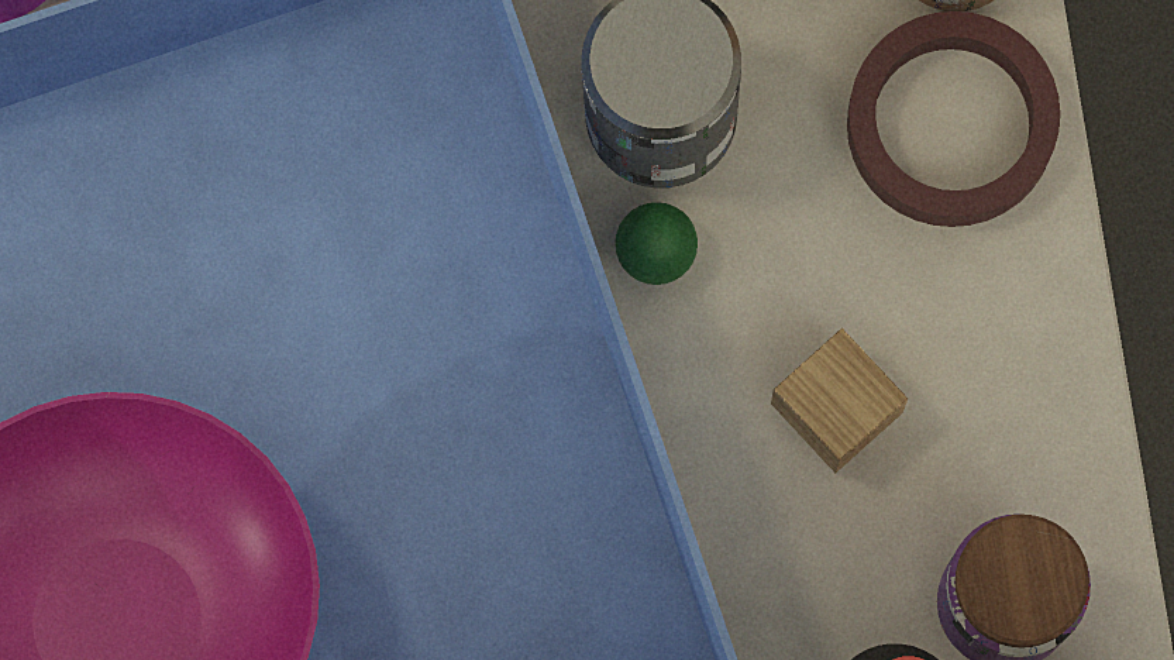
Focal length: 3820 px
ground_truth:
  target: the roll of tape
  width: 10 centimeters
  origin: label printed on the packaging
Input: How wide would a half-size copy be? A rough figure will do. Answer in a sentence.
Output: Going by the figure you gave, it's 5 centimeters.
